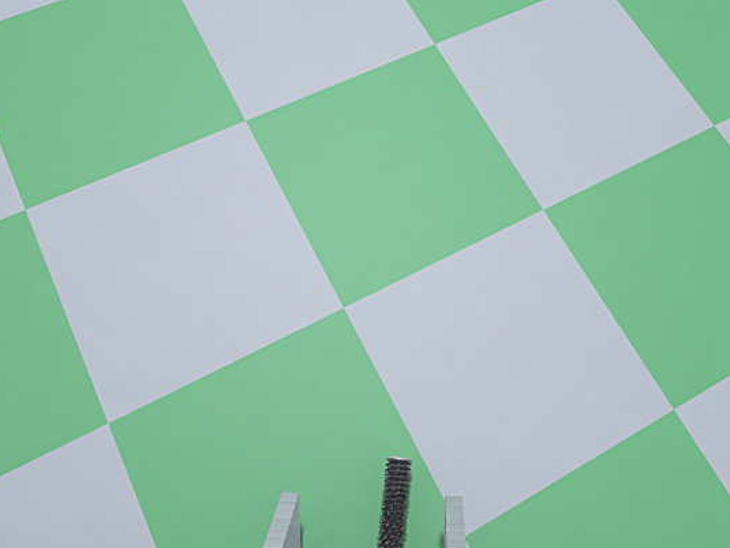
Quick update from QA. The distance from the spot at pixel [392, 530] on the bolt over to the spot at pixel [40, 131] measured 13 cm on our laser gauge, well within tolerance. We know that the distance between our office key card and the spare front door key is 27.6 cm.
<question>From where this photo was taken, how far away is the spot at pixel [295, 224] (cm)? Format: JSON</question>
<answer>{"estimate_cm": 17.9}</answer>
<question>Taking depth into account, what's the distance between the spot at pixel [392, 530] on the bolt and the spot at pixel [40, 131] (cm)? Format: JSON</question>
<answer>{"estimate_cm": 13}</answer>
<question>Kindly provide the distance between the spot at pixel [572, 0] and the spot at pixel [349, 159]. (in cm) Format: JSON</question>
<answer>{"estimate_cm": 8.5}</answer>
